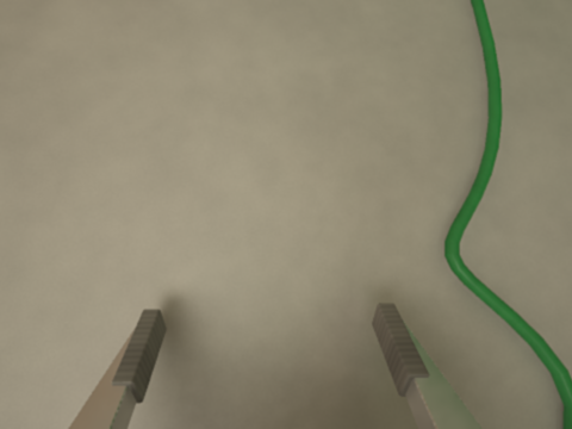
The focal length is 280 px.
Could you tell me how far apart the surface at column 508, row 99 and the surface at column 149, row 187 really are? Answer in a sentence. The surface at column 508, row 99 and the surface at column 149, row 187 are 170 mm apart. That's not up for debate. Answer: The 3D distance between the surface at column 508, row 99 and the surface at column 149, row 187 comes to 170 mm.
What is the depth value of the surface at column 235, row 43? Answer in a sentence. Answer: The camera sees the surface at column 235, row 43 at a depth of 133 mm.
